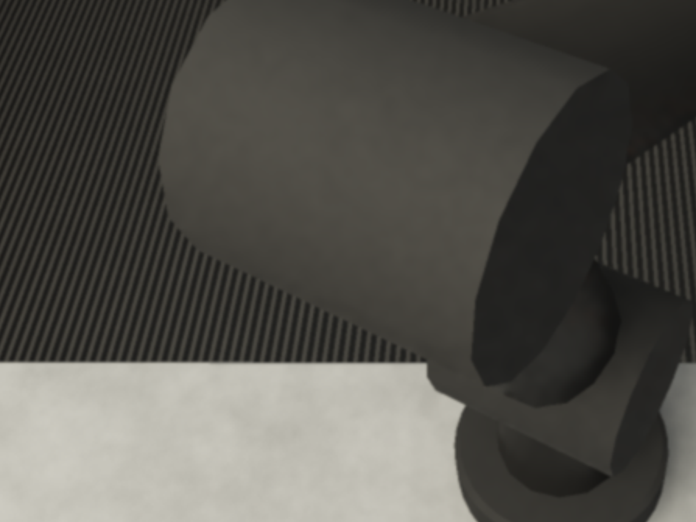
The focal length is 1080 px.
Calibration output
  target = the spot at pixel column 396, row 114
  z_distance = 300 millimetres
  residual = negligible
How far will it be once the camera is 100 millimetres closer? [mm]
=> That comes to 200 millimetres.
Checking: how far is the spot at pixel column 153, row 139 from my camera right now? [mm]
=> Depth: 2355 millimetres.
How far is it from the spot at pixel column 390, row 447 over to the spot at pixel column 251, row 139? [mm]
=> 443 millimetres
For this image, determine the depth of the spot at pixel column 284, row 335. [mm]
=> The camera is 1988 millimetres from the spot at pixel column 284, row 335.
